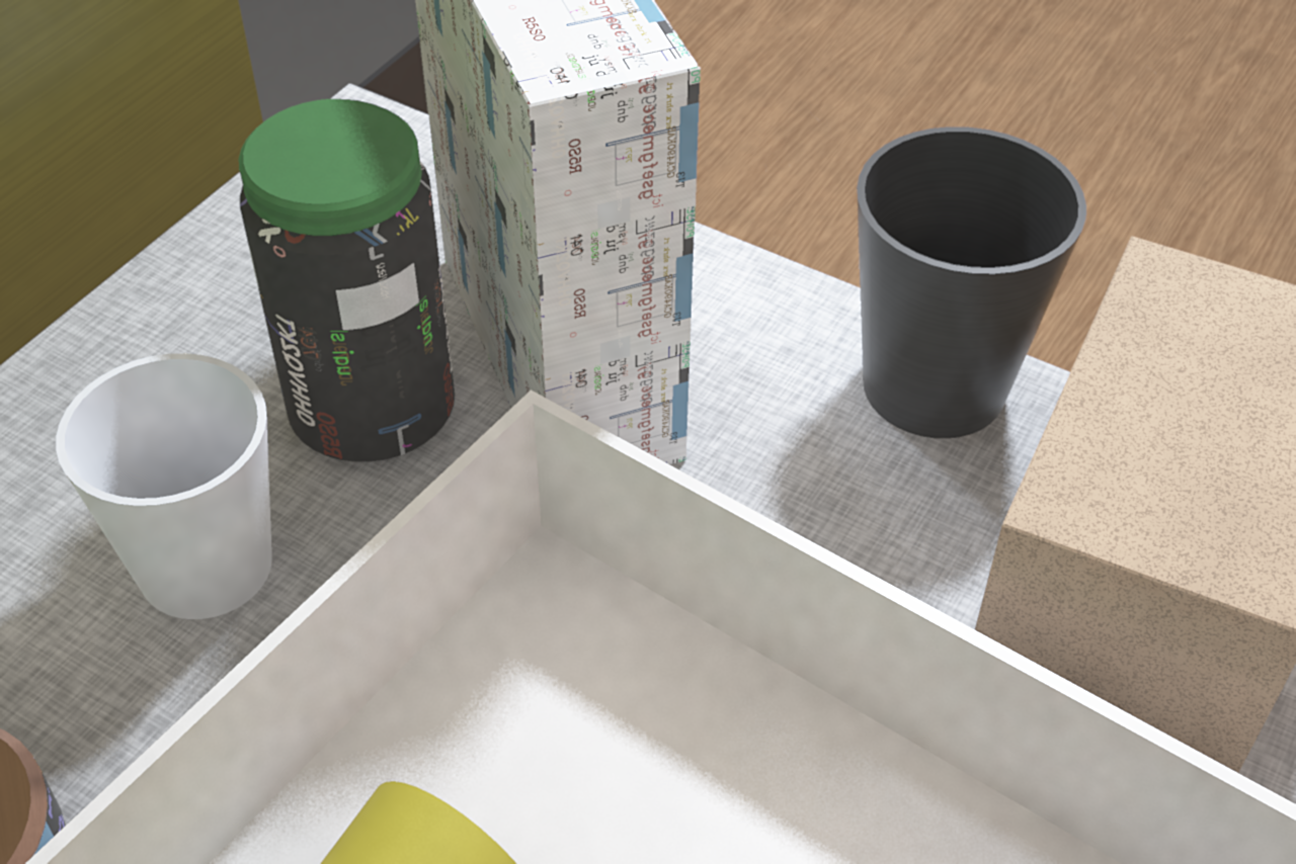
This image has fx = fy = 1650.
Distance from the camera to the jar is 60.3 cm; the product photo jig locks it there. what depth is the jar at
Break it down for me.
Depth = 60.3 cm (from the question)
So the depth is 60.3 cm.
